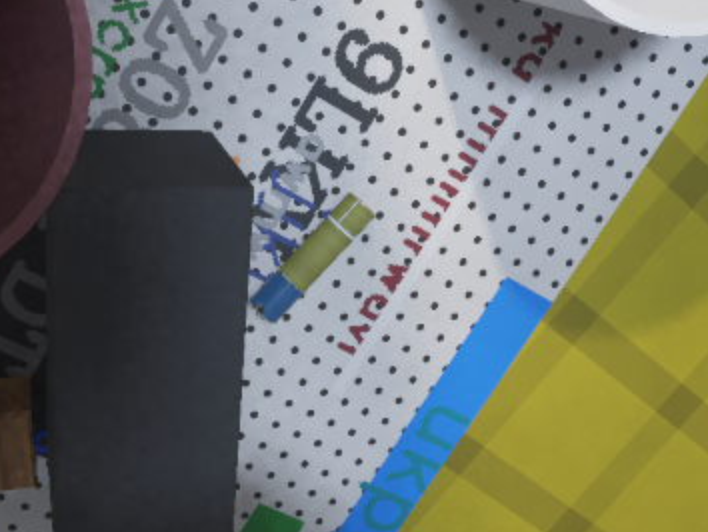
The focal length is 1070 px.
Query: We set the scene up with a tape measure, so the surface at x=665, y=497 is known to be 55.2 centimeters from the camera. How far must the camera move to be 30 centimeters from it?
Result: 25.2 centimeters
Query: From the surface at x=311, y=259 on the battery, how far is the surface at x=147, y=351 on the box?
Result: 10.1 centimeters
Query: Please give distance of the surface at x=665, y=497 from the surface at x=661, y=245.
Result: 13.7 centimeters
